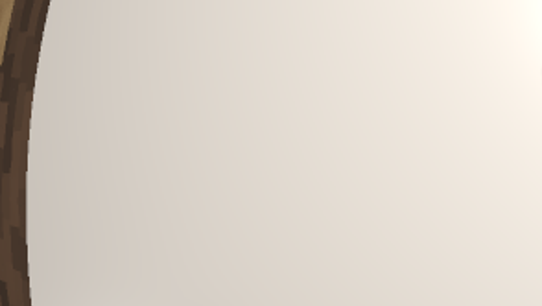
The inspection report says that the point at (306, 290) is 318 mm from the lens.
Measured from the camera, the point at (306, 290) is 318 mm away.
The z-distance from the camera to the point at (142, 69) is 355 mm.
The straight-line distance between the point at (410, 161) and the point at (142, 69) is 226 mm.
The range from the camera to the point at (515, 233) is 275 mm.
